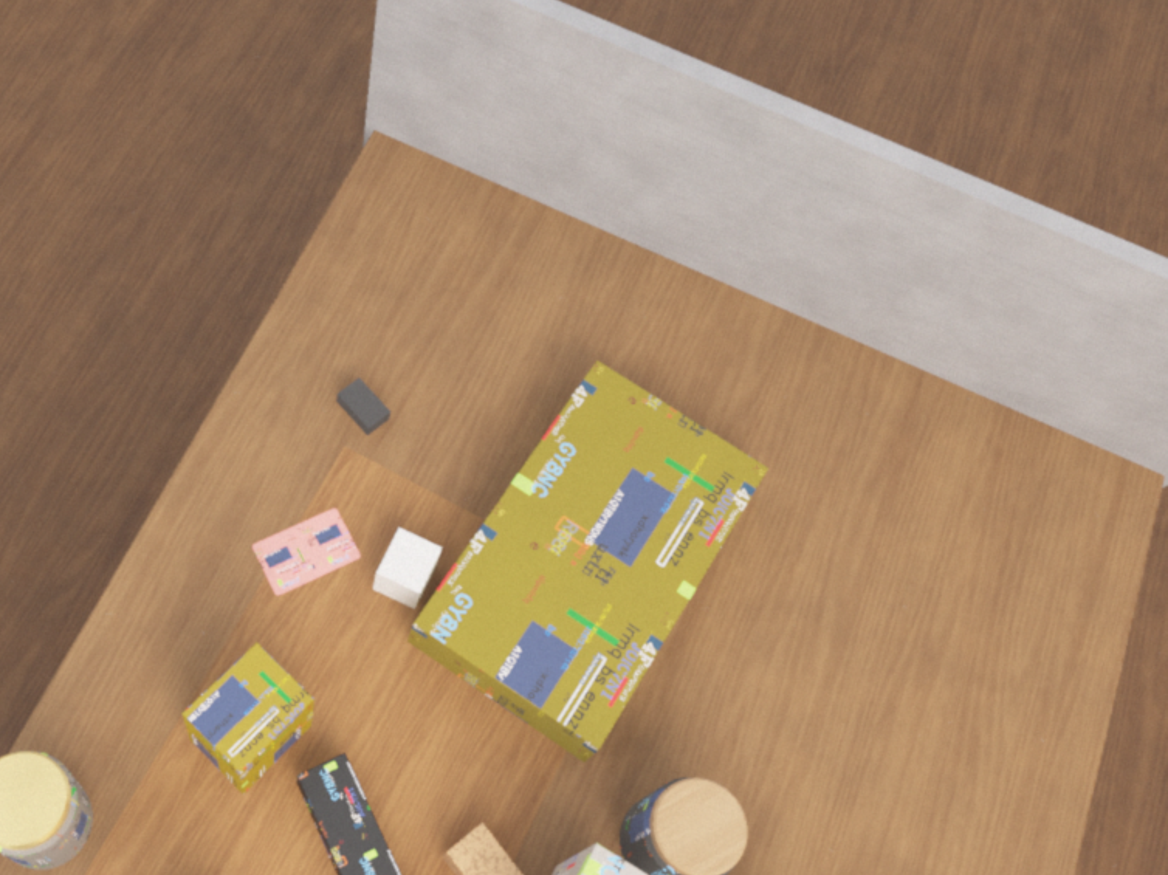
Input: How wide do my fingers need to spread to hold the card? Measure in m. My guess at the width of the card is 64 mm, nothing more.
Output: Approximately 0.054 meters
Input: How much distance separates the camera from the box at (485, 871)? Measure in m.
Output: Approximately 1.125 meters
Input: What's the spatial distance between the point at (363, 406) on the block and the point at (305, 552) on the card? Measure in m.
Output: Approximately 0.151 meters
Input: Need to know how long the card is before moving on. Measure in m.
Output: Approximately 0.085 meters
